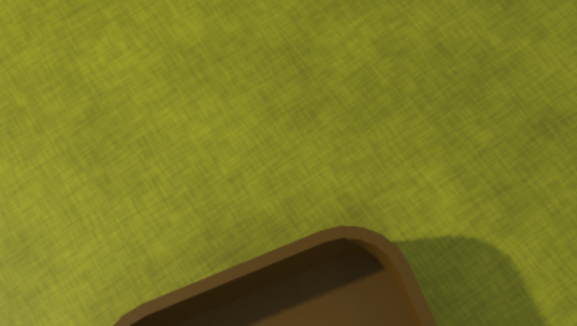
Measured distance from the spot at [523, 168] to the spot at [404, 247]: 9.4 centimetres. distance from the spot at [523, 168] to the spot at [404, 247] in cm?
9.4 centimetres, as you mentioned.
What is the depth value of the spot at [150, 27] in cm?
The camera is 54.8 centimetres from the spot at [150, 27].
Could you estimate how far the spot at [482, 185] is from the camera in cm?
46.1 centimetres.
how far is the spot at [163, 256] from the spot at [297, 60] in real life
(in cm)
I get 16.5 centimetres.
